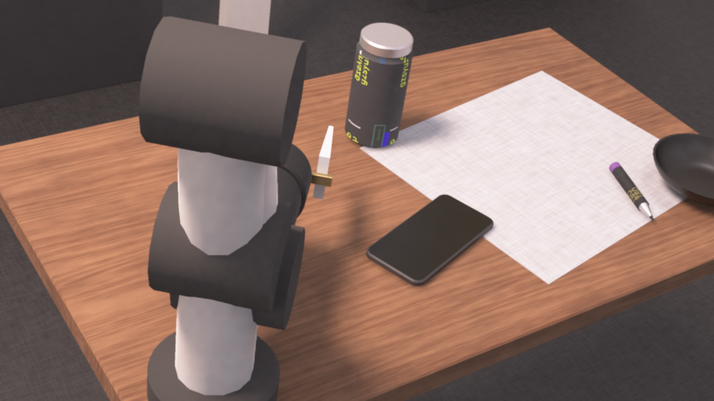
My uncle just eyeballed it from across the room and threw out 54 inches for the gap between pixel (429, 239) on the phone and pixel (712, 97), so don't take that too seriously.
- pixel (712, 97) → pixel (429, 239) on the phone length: 85 inches
